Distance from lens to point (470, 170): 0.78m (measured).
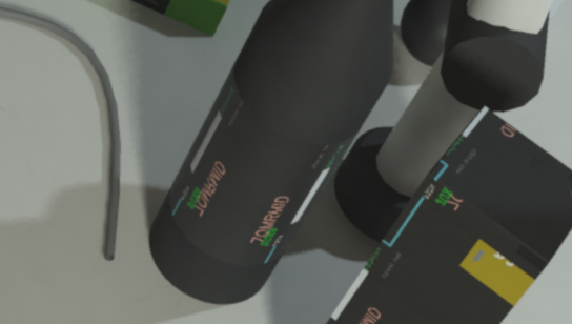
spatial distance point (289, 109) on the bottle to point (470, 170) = 0.09m.
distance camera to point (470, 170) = 0.78m.
